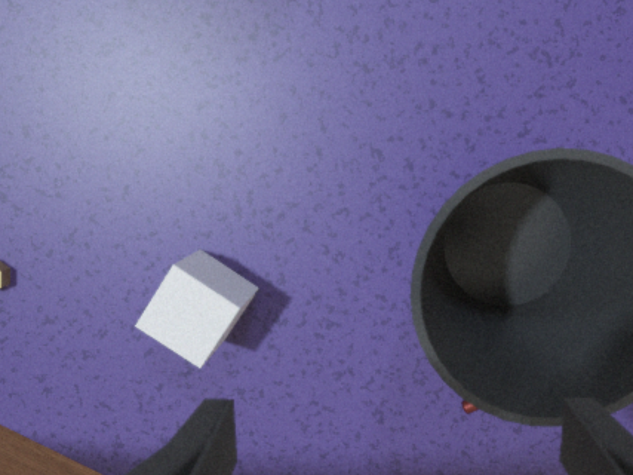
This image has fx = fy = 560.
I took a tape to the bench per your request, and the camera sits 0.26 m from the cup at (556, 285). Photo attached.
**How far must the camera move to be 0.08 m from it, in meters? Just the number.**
0.18

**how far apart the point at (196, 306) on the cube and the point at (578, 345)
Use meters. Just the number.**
0.165

